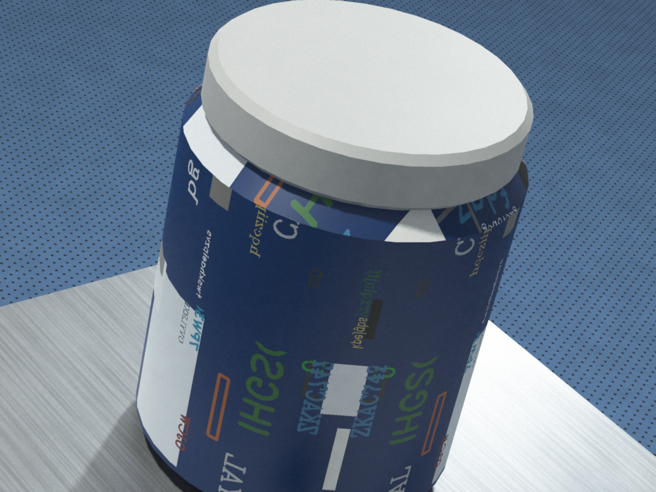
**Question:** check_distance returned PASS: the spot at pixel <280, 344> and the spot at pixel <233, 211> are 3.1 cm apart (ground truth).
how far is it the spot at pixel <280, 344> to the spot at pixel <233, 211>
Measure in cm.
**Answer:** 3.1 cm

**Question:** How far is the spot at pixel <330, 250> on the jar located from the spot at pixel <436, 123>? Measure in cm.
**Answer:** About 3.5 cm

